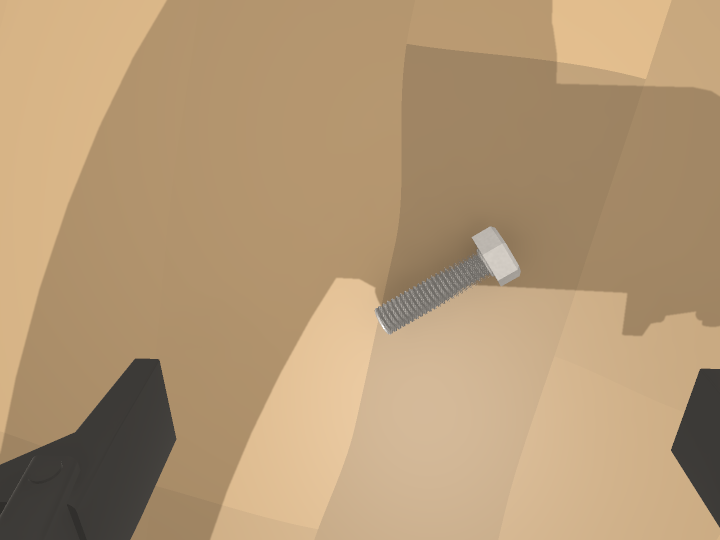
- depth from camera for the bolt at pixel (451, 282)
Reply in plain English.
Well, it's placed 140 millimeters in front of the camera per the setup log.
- The distance from the camera to the bolt at pixel (451, 282) is 140 millimeters.
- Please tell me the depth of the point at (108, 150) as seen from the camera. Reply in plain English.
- The range from the camera to the point at (108, 150) is 149 millimeters.
